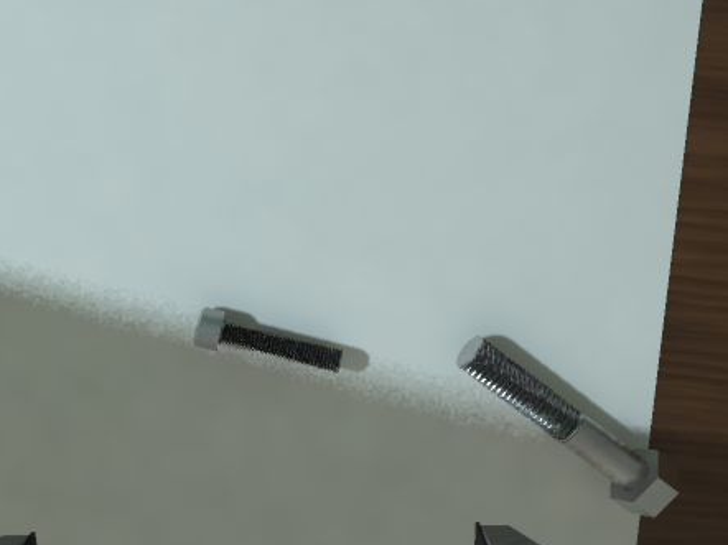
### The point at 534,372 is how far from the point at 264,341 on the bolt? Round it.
9 cm.

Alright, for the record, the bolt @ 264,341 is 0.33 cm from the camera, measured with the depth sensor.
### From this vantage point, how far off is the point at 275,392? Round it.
24 cm.

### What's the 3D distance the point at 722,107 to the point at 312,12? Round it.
12 cm.

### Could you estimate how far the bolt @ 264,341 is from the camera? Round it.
I think there's been a mix-up: it looks like 23 cm, not 0.33 cm.

